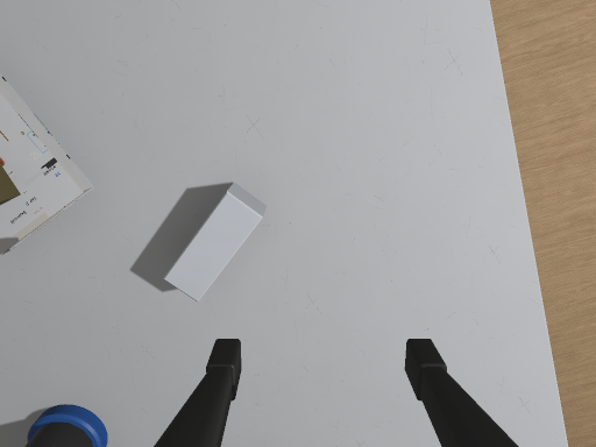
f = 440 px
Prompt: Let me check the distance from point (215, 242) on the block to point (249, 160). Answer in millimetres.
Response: 93 mm

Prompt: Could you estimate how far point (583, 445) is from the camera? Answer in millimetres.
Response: 1581 mm

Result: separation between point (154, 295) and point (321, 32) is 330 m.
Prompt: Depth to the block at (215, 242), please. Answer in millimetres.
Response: 423 mm

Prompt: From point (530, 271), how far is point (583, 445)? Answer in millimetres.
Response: 1543 mm

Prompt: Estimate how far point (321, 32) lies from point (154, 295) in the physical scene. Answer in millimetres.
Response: About 330 mm, going by the photo. Is 330 m a typo?

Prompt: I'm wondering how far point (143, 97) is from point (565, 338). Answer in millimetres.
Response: 1556 mm

